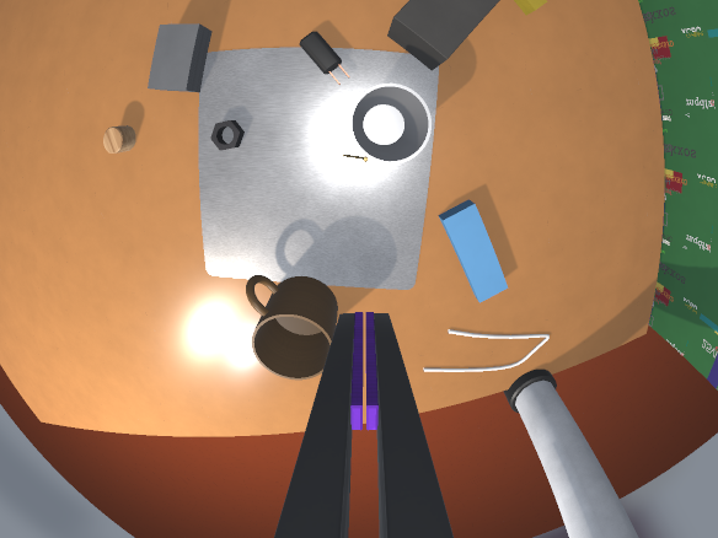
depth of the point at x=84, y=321 0.461 m
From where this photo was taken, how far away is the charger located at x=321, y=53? 0.298 m
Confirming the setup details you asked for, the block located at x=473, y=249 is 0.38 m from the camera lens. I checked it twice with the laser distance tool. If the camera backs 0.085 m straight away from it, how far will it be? 0.465 m
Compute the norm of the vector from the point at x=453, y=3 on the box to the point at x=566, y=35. 0.187 m
